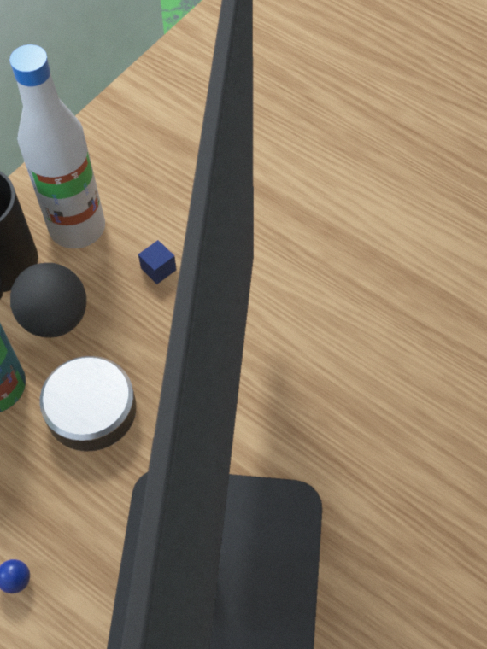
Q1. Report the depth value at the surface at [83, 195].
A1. around 895 mm

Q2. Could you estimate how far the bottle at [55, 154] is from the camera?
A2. around 834 mm

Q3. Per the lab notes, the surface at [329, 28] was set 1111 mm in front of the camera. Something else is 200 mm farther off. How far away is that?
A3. 1311 mm

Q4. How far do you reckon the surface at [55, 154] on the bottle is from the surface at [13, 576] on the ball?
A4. around 371 mm

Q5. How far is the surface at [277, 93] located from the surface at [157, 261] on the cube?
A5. around 277 mm

